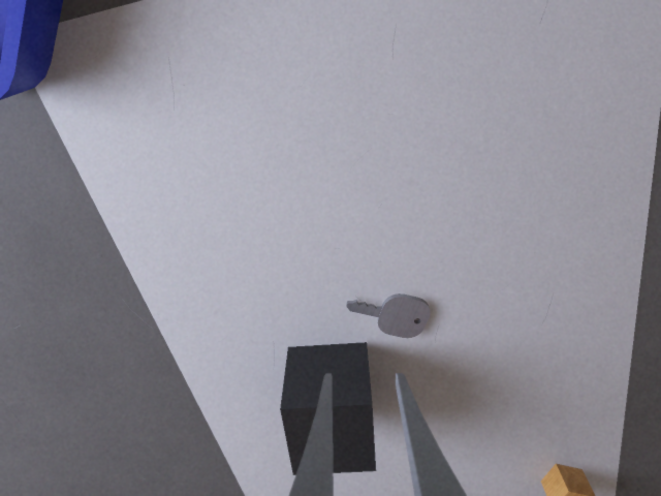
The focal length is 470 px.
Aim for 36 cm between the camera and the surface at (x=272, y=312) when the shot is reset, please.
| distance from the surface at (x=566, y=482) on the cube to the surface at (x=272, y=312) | 23.6 cm |
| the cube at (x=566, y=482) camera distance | 32.1 cm |
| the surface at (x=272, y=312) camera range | 26.9 cm |
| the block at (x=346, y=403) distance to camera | 24.1 cm |
